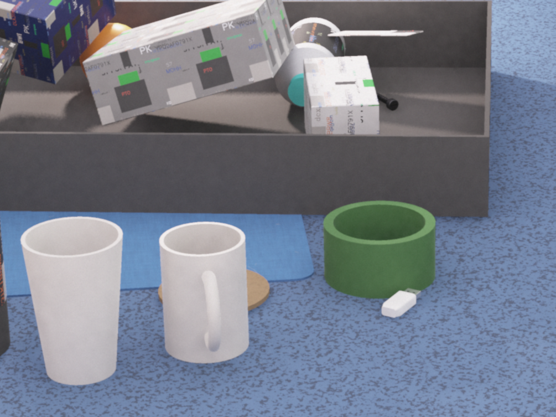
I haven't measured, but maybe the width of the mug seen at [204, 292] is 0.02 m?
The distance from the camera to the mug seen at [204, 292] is 1.6 m.
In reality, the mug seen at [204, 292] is 0.06 m wide.
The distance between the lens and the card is 2.14 m.
